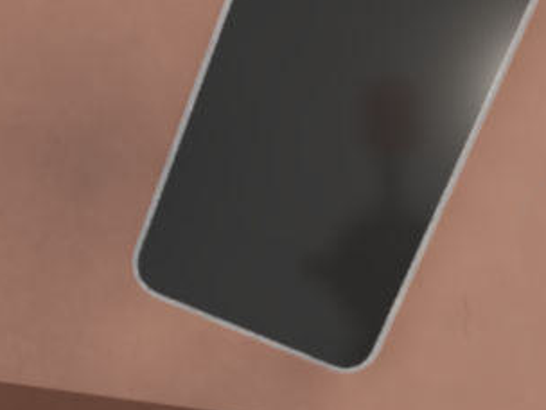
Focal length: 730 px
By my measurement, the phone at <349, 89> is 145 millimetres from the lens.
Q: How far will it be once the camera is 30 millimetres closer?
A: 115 millimetres
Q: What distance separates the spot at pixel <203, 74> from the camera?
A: roughly 150 millimetres
